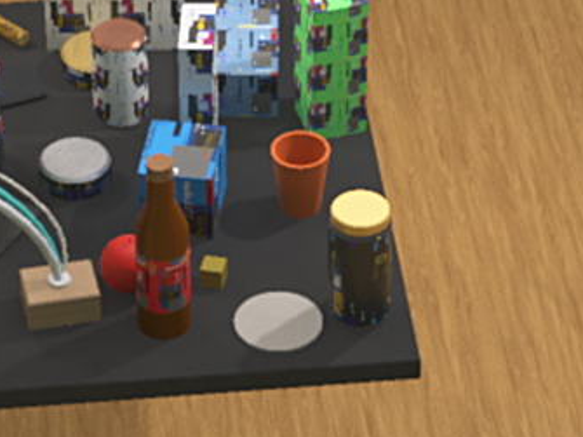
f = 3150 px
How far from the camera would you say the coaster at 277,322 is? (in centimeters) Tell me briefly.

354 cm.

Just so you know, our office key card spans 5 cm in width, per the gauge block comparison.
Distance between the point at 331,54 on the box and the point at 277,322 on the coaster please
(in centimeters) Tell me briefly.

Straight line: 37 cm.

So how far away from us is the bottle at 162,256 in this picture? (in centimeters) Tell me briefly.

Approximately 345 cm.

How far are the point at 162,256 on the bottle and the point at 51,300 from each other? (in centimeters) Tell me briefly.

Close to 15 cm.

